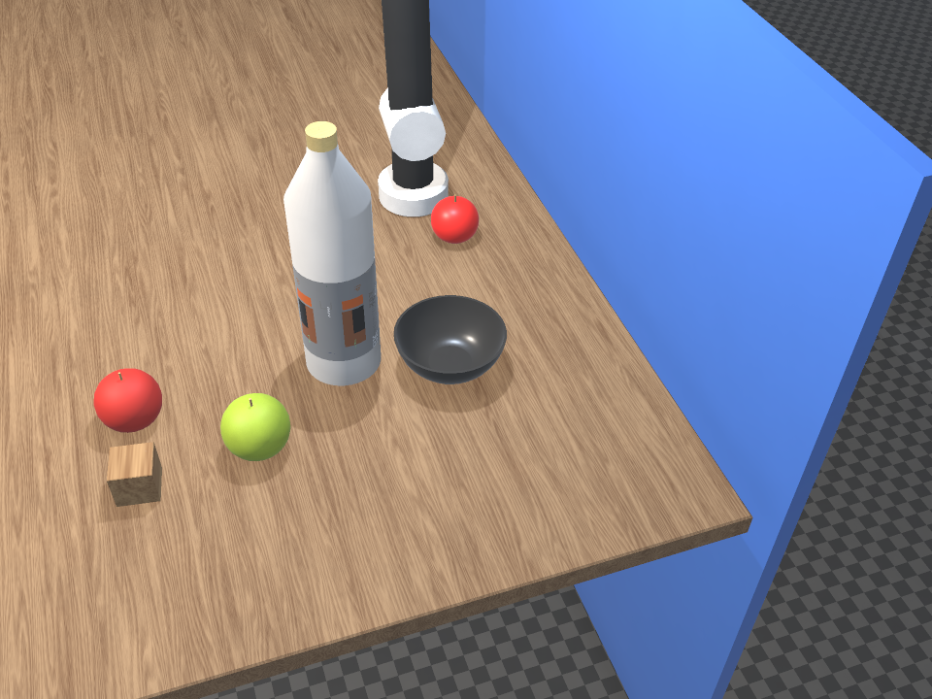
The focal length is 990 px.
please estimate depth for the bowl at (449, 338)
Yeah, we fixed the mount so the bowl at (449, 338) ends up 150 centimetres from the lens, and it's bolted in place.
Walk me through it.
Distance from the camera = 150.0 cm (your figure)
No estimate is needed, so the answer is 150.0 cm.
